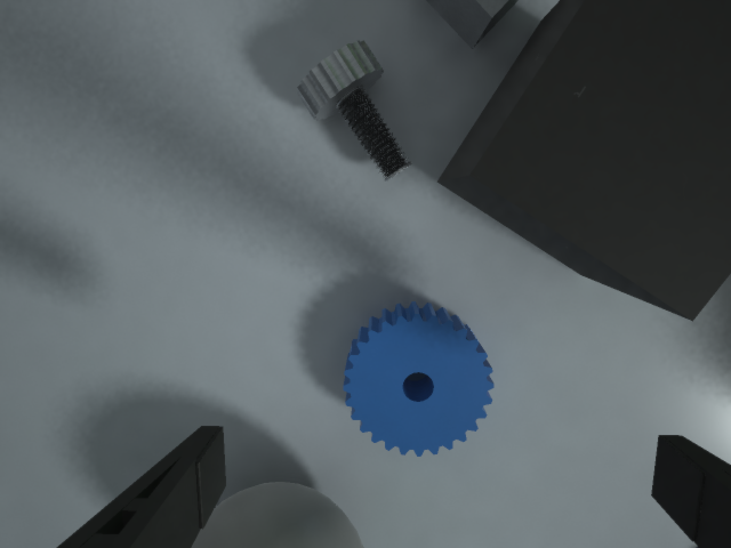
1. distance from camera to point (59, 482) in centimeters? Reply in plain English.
The range from the camera to point (59, 482) is 17.2 centimeters.
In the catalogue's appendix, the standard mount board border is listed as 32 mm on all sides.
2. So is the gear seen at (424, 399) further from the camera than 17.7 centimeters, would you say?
No
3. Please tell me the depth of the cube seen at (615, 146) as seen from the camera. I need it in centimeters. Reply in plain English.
The cube seen at (615, 146) has a depth from the camera of 9.3 centimeters.
